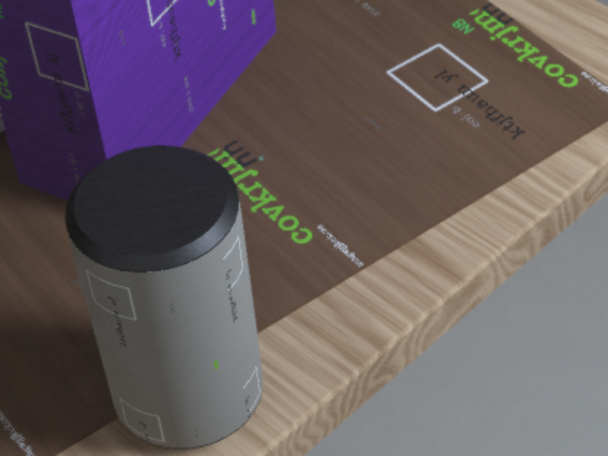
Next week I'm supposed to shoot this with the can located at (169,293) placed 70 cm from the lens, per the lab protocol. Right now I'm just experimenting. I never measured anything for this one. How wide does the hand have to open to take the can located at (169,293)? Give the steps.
Depth ≈ 55.5 cm
Endpoints: (91, 316), (249, 277)
Apparent size = √((249 − 91)² + (316 − 277)²) = 163 px
Focal length ≈ 1420 px
Actual size = depth × apparent size ÷ focal length = 55.5 × 163 ÷ 1420 = 6.4 cm
